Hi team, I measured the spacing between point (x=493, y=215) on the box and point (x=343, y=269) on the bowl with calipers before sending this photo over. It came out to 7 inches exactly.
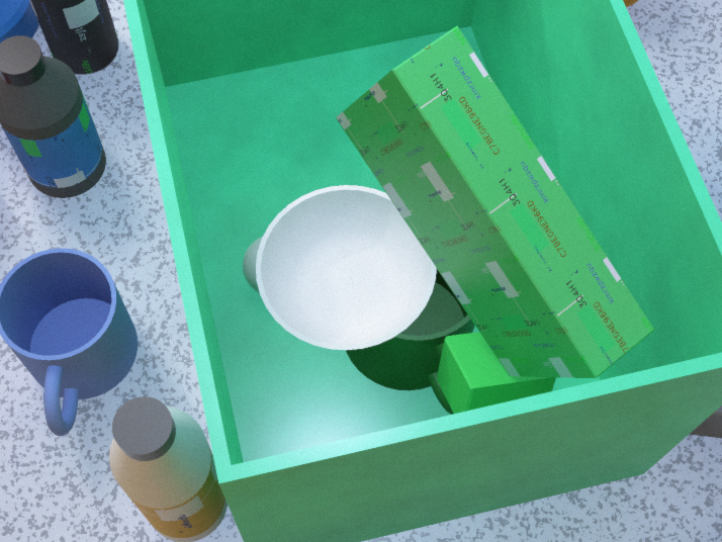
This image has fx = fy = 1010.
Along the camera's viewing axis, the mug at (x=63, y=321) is 29 inches out.
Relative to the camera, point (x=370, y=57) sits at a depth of 34 inches.
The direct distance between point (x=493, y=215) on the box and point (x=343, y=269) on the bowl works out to 7 inches.
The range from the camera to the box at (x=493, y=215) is 20 inches.
